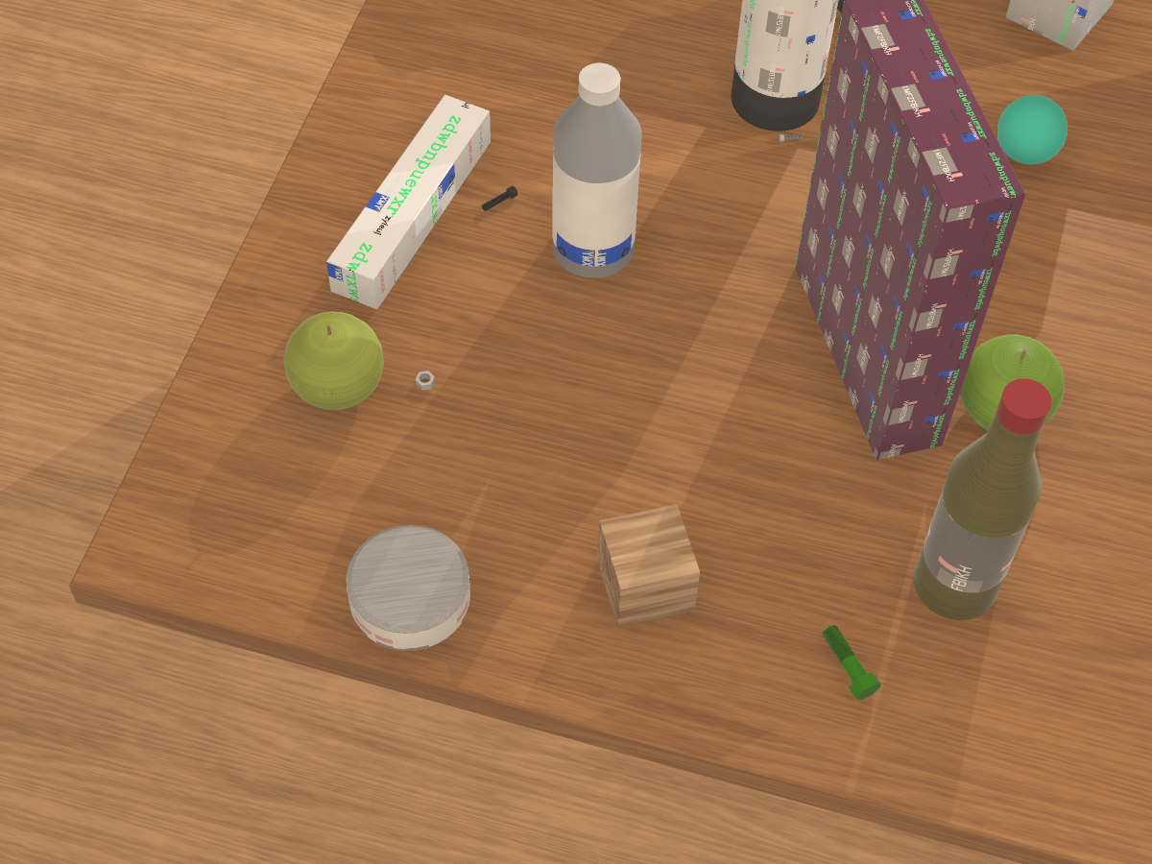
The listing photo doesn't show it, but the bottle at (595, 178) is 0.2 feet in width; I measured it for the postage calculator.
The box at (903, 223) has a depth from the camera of 3.8 feet.
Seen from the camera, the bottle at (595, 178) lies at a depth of 4.3 feet.
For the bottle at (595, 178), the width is 0.2 feet.
